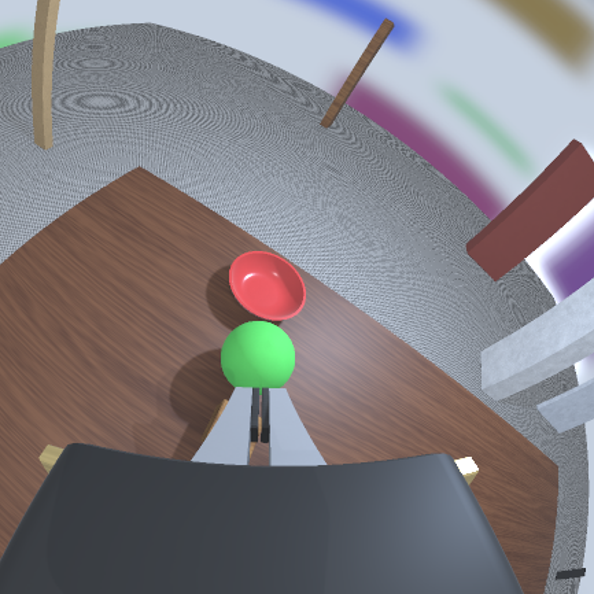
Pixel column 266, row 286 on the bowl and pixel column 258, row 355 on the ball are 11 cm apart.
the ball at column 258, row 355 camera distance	18.9 cm
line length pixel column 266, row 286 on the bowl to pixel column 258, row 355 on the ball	11 cm
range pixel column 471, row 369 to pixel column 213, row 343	146.6 cm
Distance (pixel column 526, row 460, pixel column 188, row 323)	55.9 cm
